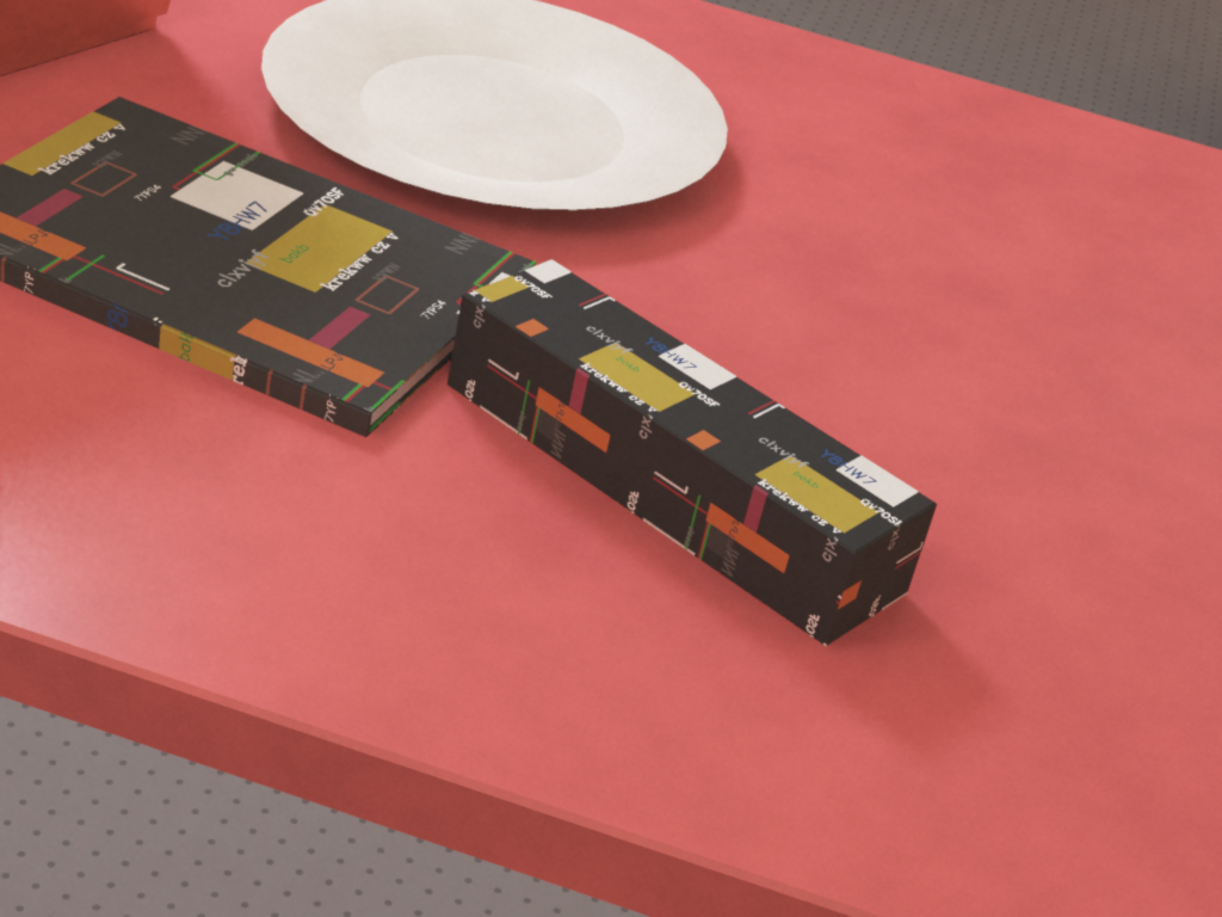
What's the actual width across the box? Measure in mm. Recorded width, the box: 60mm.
60mm

